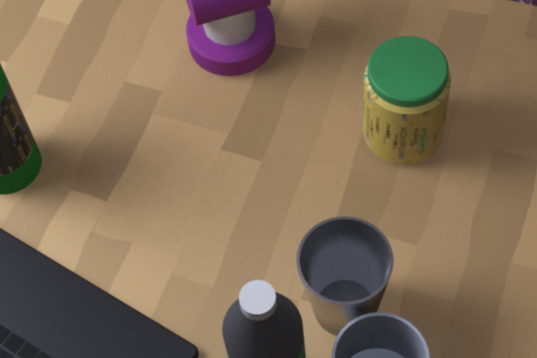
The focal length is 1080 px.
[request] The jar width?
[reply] The jar has a width of 86 millimetres.
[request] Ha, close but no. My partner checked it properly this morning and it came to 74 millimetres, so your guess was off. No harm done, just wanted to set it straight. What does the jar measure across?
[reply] The true width of the jar is 74 millimetres.
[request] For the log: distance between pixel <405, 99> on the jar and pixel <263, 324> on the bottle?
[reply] Between pixel <405, 99> on the jar and pixel <263, 324> on the bottle, the distance is 261 millimetres.
